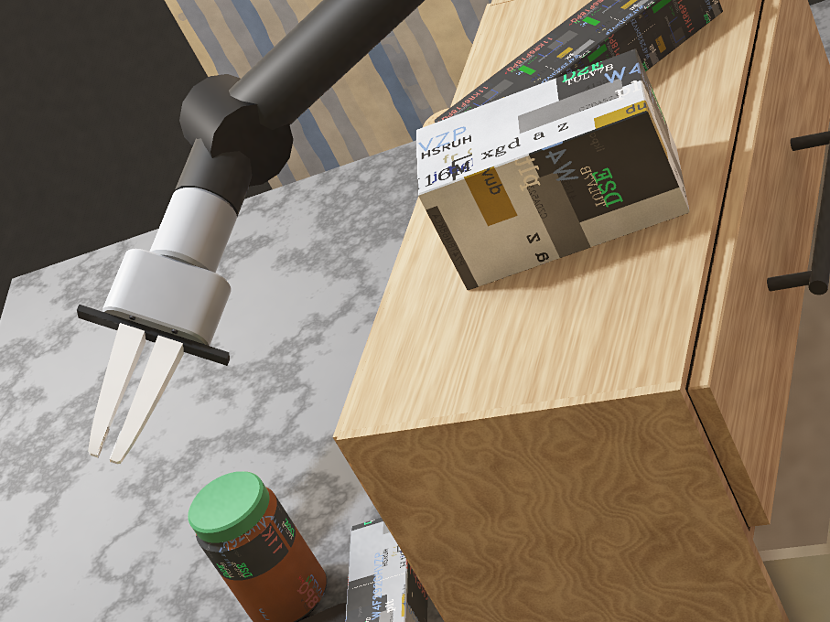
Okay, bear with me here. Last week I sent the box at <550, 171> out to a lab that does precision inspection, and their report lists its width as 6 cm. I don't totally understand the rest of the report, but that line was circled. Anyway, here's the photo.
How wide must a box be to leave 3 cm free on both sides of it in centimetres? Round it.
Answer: 12 cm
